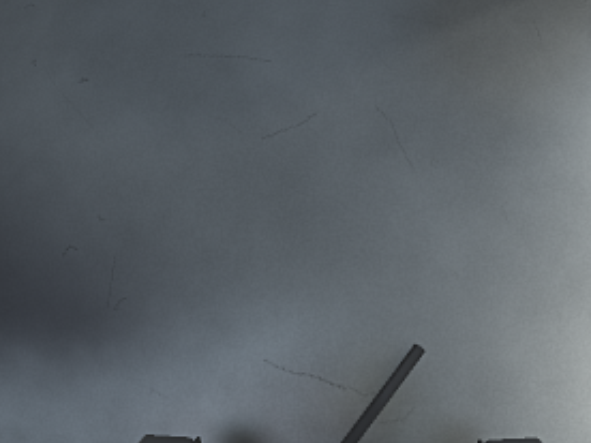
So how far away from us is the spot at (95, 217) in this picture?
16.7 cm

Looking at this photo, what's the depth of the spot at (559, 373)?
13.8 cm

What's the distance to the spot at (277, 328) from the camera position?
15.1 cm

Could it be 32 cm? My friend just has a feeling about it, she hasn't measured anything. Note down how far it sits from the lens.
15.1 cm

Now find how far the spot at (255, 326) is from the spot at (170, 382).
2.8 cm

